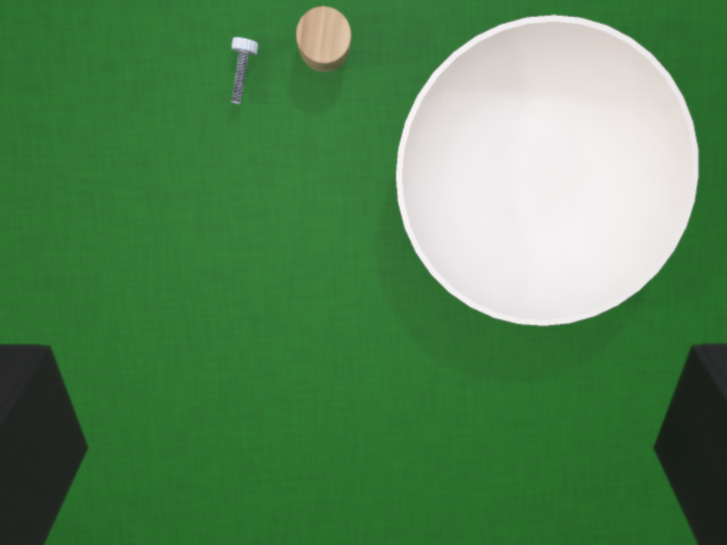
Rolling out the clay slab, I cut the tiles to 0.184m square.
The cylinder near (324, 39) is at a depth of 0.349m.
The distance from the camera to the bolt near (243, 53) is 0.365m.
